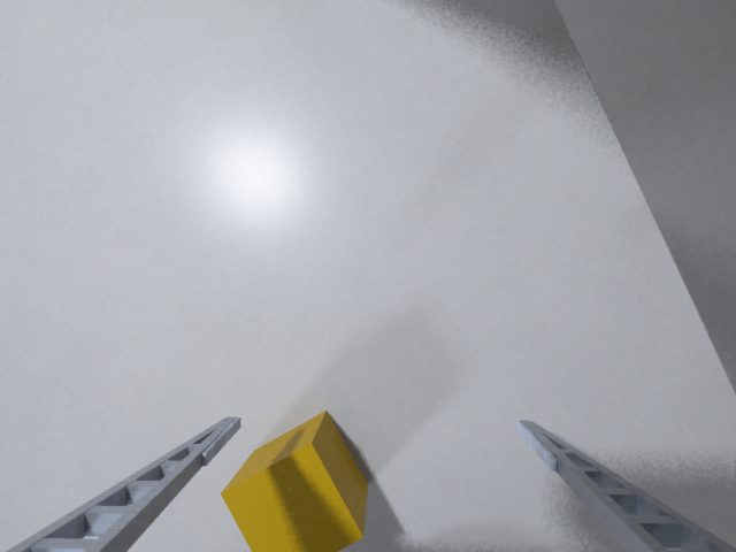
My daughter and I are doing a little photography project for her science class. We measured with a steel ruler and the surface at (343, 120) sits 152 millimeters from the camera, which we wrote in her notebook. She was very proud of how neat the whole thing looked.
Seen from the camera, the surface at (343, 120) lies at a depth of 152 millimeters.
